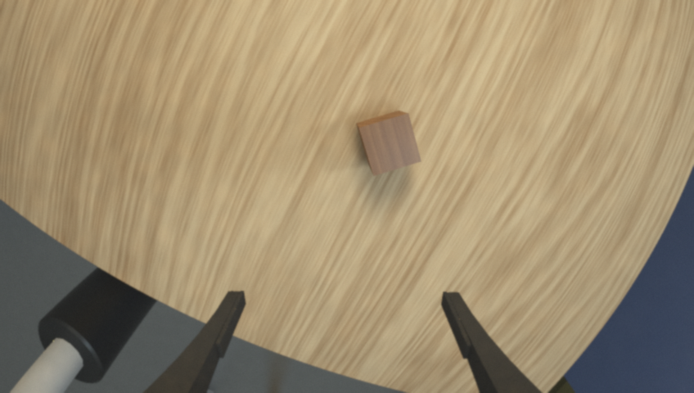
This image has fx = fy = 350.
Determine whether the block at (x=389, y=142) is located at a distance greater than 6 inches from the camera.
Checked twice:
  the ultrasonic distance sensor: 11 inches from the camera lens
Yes.
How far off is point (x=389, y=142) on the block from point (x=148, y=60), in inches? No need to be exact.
7
